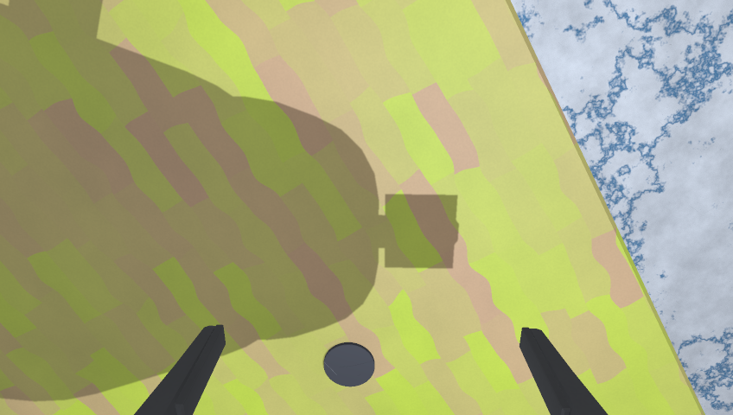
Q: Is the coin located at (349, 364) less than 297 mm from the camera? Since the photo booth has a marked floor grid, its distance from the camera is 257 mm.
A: Yes.
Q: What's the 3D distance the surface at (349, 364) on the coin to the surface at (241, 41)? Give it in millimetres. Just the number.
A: 174
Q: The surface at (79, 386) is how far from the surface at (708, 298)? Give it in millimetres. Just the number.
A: 1208
